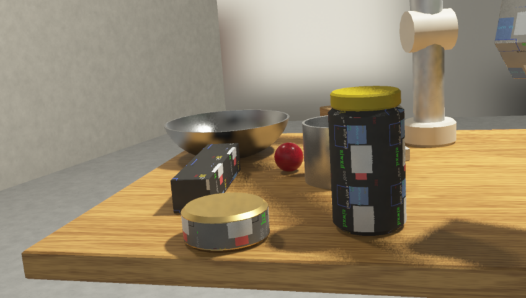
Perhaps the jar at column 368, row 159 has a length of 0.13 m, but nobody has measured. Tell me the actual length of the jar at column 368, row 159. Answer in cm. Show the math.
Depth ~ 58.9 cm
Edges: (365, 86), (368, 235)
Apparent size = sqrt((368 - 365)**2 + (235 - 86)**2) = 149 px
Focal length ~ 620 px
True size = depth * apparent size / focal length = 58.9 * 149 / 620 = 14.2 cm
